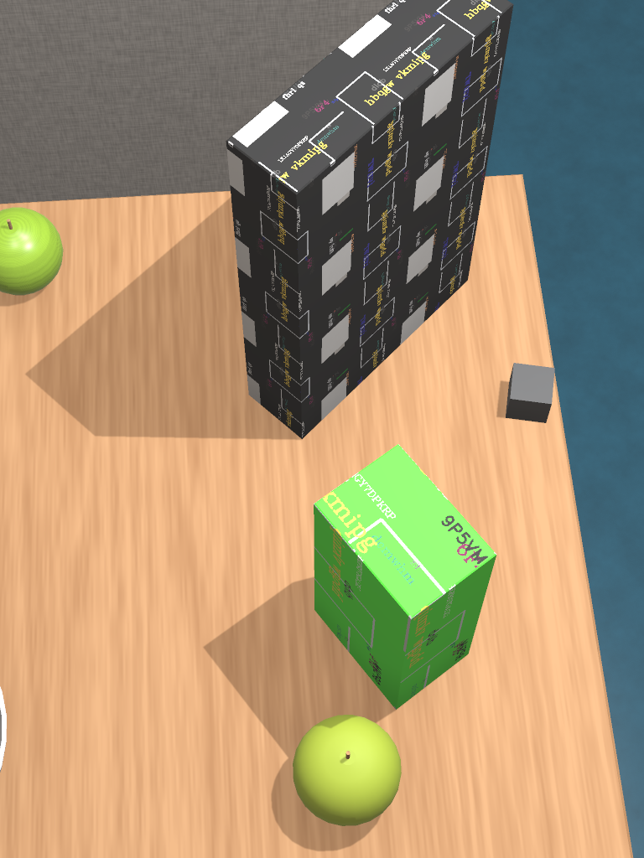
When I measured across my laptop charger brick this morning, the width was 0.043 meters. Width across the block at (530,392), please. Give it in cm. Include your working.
Distance ≈ 105.7 cm
Edge pixels: (508, 390), (552, 395)
Span in the image = √((552 - 508)² + (395 - 390)²) = 44 px
Focal length ≈ 1480 px
Real span = distance × span in the image / focal length = 105.7 × 44 / 1480 = 3.1 cm
